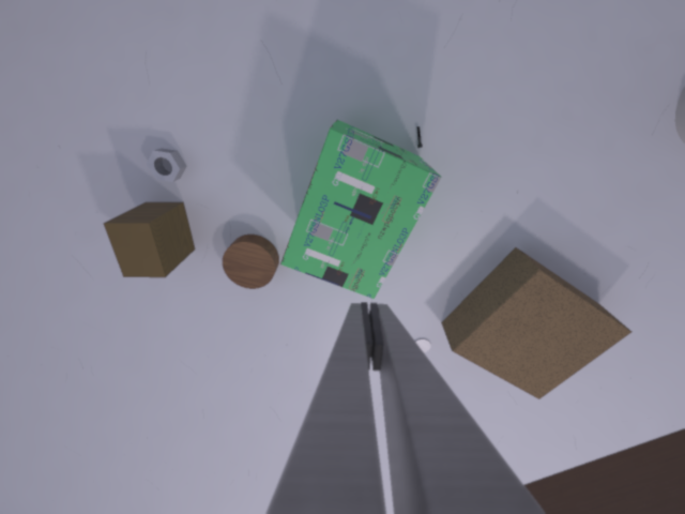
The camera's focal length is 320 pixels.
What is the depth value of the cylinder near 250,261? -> Looks like 12.3 inches.
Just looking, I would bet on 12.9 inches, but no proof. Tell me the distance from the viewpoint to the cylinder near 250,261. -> Roughly 12.3 inches.
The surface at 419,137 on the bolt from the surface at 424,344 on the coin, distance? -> ~9.1 inches
